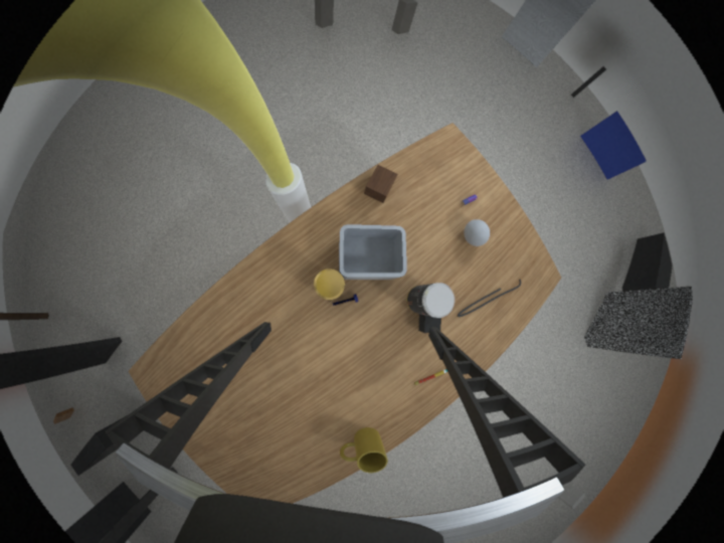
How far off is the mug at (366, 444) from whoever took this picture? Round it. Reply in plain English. The camera is separated from the mug at (366, 444) by 44 cm.
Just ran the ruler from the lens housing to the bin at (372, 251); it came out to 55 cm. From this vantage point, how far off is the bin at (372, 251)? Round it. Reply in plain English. Along the camera's viewing axis, the bin at (372, 251) is 55 cm out.
